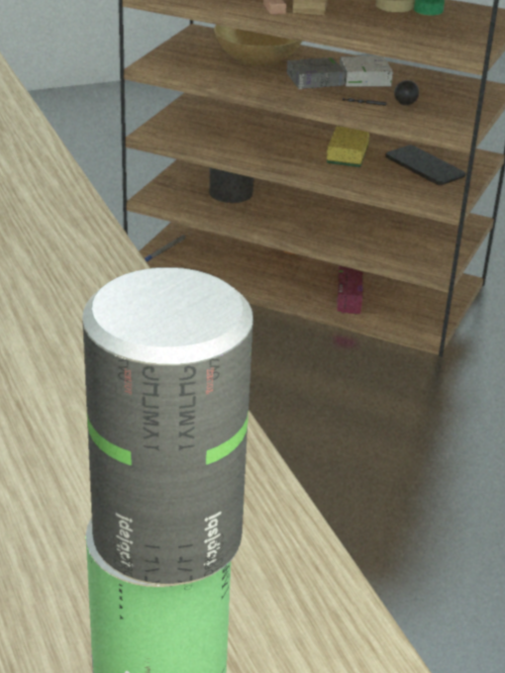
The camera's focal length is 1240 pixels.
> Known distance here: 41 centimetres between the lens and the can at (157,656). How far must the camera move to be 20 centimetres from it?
21 centimetres
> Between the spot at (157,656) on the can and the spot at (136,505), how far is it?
7.1 centimetres
